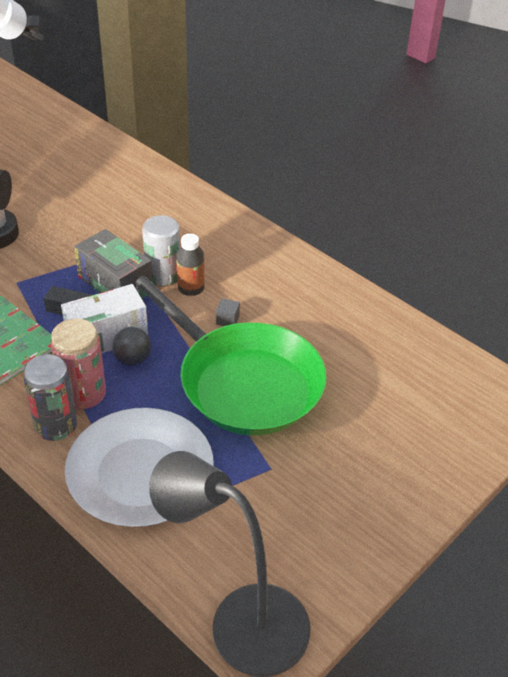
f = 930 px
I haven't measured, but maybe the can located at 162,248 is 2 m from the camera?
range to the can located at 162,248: 1.7 m.
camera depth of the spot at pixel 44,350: 1.6 m.
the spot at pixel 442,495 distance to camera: 1.4 m.
